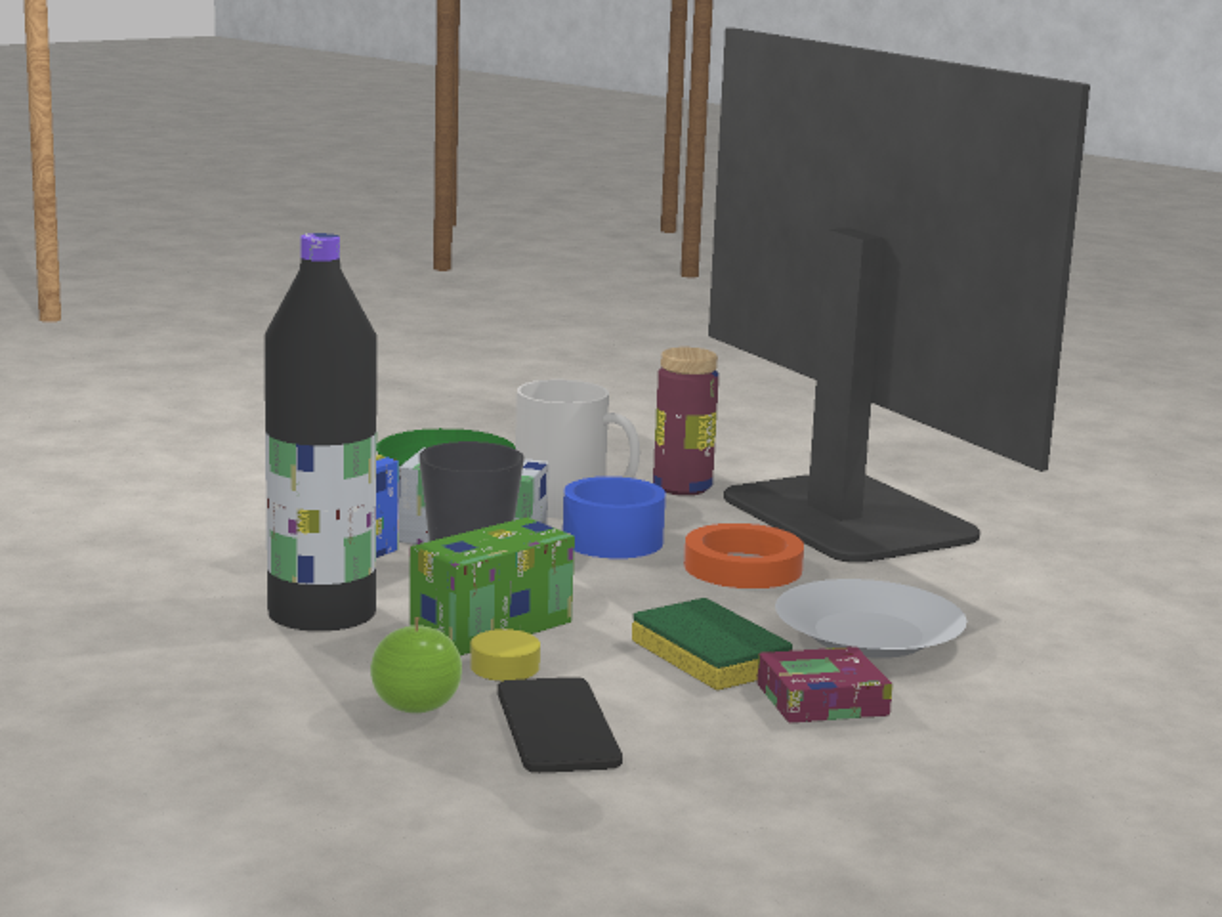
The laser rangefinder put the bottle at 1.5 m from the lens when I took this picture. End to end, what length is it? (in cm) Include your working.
Depth = 150.0 cm (from the question)
Edges: (319, 234), (319, 631)
Size in pixels = 631 - 234 = 397 px
Focal length ≈ 1920 px
Physical size = depth · size in pixels / focal length = 150.0 · 397 / 1920 = 31.0 cm
